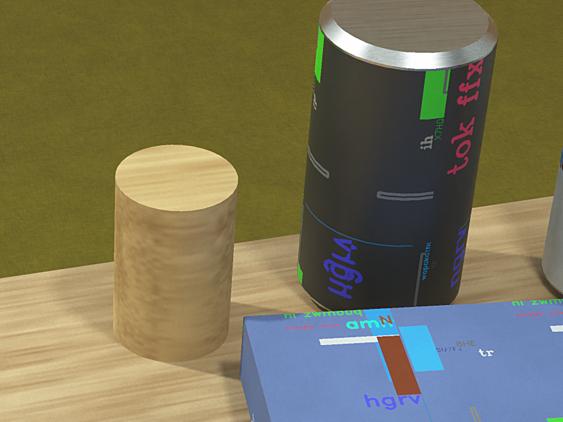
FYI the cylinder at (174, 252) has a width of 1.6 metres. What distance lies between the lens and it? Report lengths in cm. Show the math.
1.6 metres can't be right, so I'll go by the picture.
Physical span ~ 4.4 cm
Edge pixels: (114, 252), (233, 254)
Span in the image = sqrt((233 - 114)**2 + (254 - 252)**2) = 119 px
Focal length ~ 1750 px
Distance from the camera = focal length * physical span / span in the image = 1750 * 4.4 / 119 = 64.7 cm
